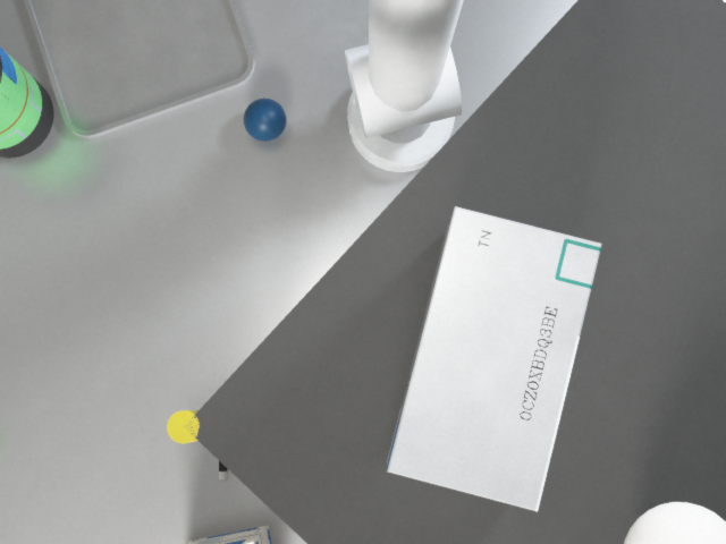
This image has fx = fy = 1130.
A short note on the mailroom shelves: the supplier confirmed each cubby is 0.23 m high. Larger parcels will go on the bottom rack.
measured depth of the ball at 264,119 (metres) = 1.1
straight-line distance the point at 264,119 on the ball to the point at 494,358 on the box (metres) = 0.64
